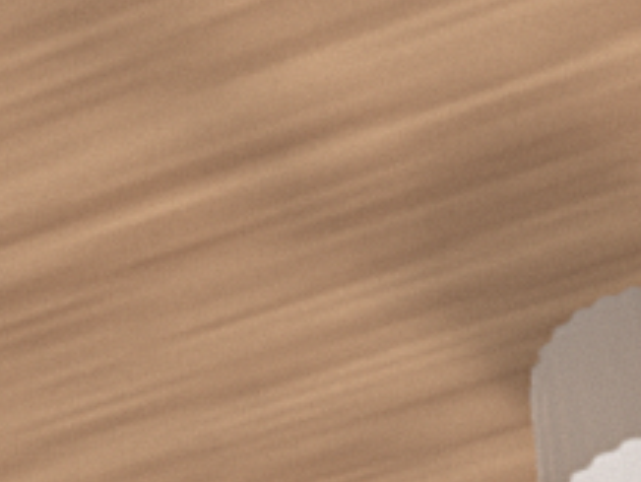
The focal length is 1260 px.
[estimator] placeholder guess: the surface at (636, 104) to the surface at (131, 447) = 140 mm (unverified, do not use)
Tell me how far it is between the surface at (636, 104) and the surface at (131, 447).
around 82 mm
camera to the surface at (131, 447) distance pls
around 175 mm
